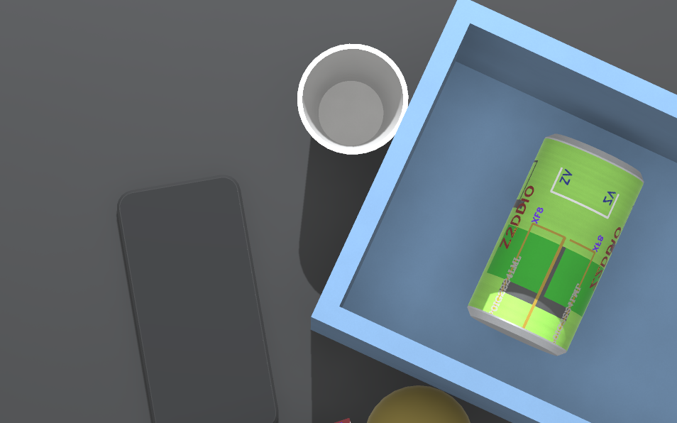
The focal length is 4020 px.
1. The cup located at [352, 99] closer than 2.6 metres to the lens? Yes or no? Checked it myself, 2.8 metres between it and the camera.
No.
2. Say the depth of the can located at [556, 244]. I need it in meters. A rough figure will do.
2.7 metres.
